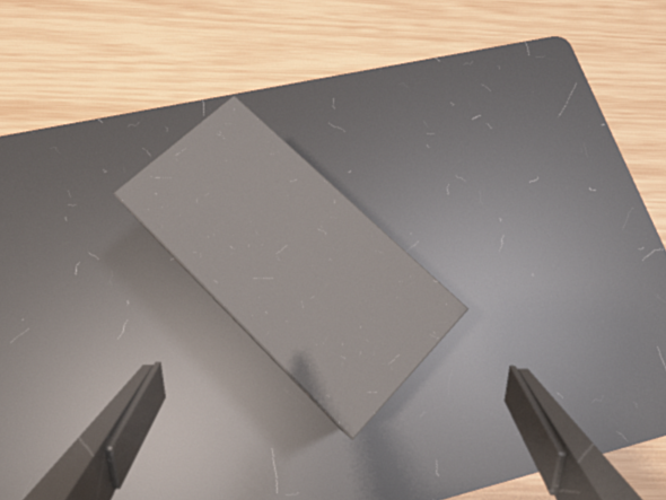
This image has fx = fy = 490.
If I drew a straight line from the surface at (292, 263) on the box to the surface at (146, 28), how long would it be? 9.4 inches
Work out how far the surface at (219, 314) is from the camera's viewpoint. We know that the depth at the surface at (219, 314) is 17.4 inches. 17.4 inches
